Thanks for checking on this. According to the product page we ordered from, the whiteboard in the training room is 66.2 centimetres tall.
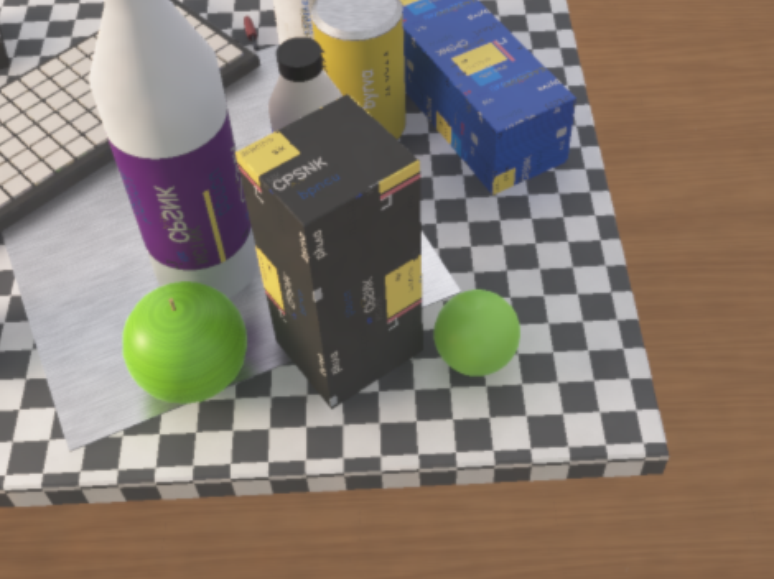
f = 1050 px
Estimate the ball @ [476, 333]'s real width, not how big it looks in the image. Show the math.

Depth: about 67.1 cm
Opposite edges: (435, 333), (519, 333)
Span in pixels = 519 - 435 = 84 px
True span = depth * span in pixels / focal length = 67.1 * 84 / 1050 = 5.4 cm
